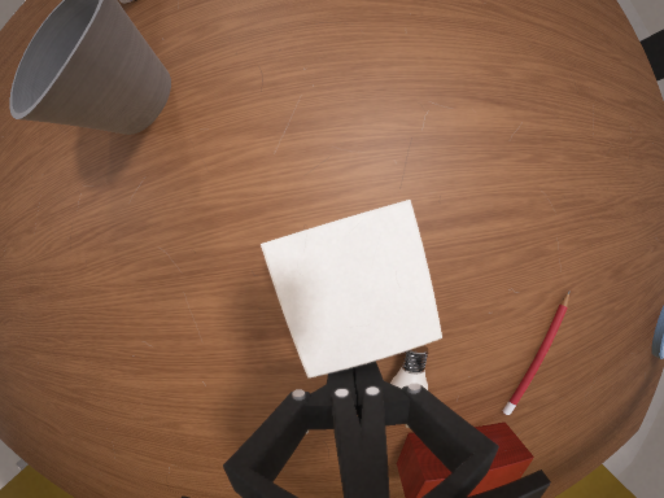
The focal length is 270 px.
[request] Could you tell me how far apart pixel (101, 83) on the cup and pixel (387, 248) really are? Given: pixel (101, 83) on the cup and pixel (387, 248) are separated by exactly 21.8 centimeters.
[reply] 21.8 centimeters.
